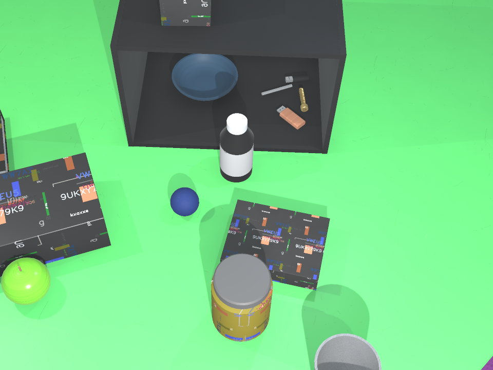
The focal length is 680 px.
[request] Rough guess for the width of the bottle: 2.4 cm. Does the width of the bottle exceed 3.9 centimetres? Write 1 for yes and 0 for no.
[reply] 1
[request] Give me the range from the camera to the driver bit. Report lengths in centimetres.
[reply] It's roughly 115.6 centimetres from the lens.
